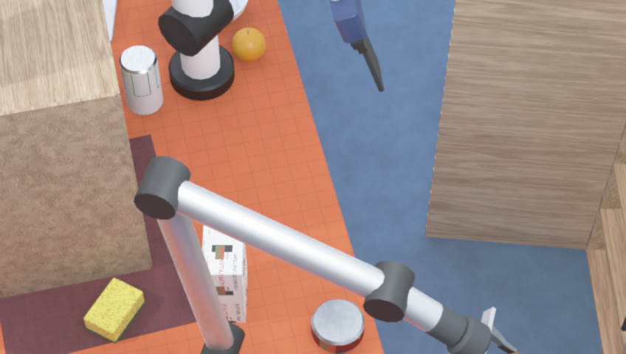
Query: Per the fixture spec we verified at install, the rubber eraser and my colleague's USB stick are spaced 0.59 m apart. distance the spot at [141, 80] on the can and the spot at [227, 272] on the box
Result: ~0.45 m
